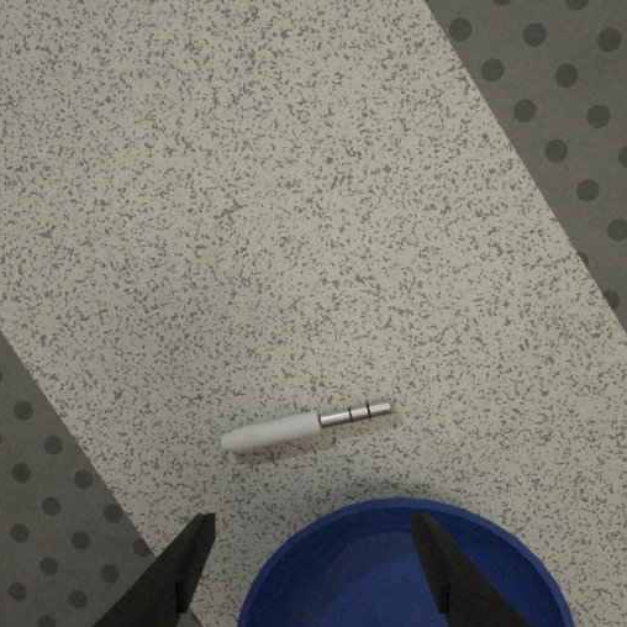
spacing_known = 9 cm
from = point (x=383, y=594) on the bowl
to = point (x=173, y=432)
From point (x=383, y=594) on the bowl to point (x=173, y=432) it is 9 cm.
